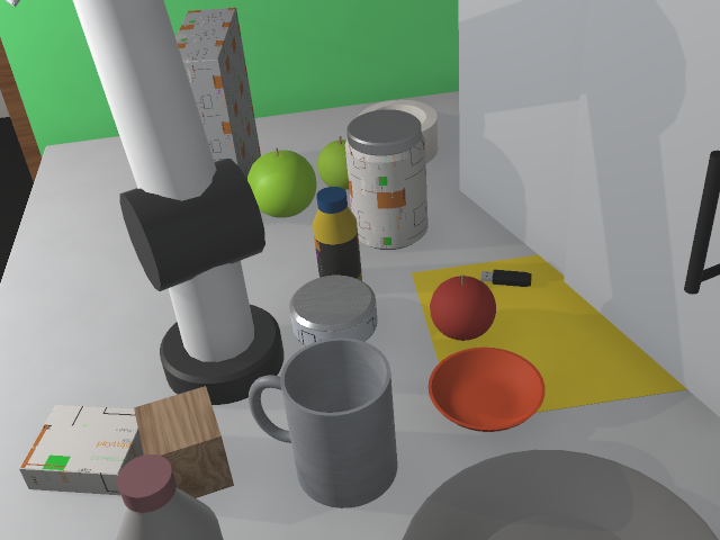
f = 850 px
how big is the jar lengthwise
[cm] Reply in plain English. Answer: Along its longest axis, the jar measures 15 cm.
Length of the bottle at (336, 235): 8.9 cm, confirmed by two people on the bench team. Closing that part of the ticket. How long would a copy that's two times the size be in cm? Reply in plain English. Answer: Going by the figure you gave, it's 17.8 cm.
